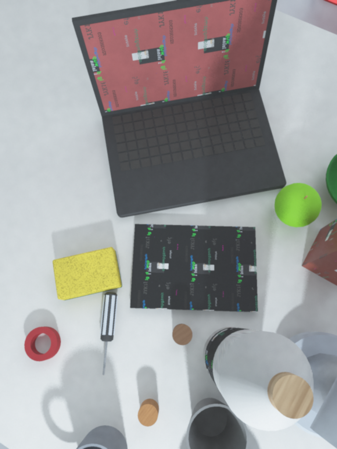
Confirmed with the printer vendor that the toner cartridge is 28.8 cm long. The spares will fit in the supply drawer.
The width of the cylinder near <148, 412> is 2.9 cm.
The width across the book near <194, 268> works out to 14 cm.
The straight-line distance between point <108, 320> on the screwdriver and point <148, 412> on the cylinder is 14.4 cm.
